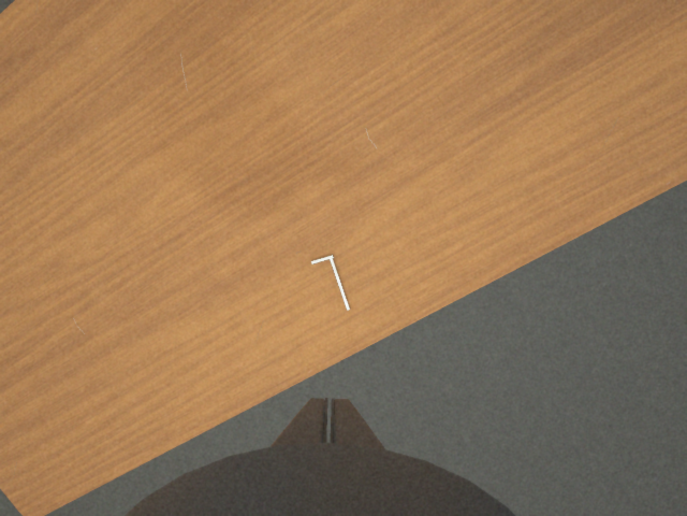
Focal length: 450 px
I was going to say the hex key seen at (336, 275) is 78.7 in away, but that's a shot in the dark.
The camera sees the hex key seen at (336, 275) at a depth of 13.4 in.
